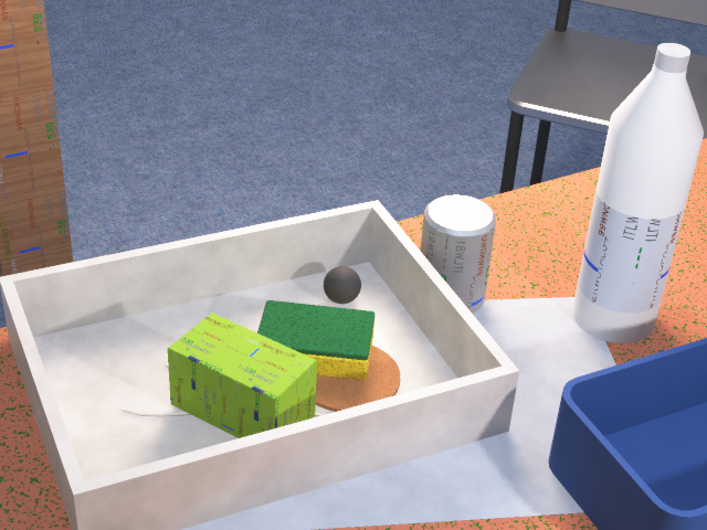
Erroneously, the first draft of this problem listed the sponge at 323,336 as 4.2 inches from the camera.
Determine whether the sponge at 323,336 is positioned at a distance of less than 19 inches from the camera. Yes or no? no
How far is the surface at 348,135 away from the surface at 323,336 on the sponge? 82.9 inches
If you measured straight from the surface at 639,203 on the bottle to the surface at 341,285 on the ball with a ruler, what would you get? 12.2 inches
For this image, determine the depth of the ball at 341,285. 47.6 inches
